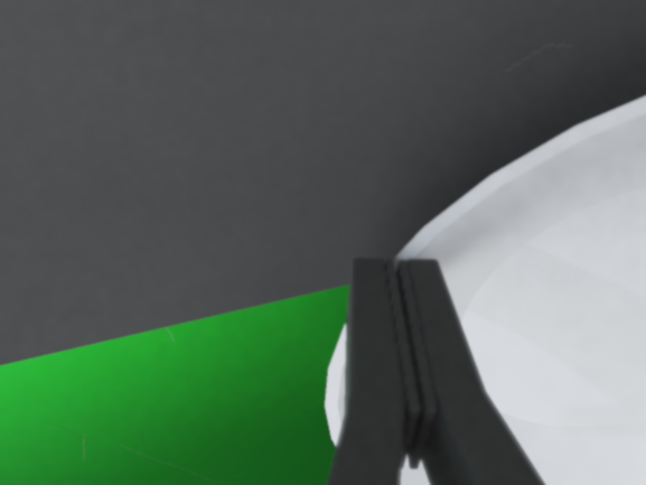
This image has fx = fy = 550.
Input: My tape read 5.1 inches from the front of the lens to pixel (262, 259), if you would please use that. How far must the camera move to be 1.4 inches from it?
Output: 3.7 inches
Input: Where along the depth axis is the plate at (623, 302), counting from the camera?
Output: 5.4 inches
